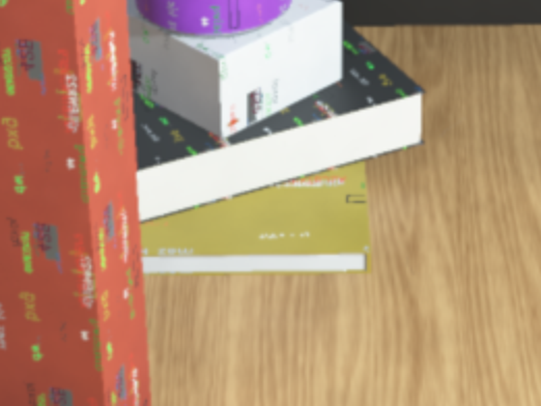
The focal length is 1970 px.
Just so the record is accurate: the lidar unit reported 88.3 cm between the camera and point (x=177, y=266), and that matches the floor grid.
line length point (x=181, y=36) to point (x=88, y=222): 22.3 cm
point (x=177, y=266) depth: 88.3 cm
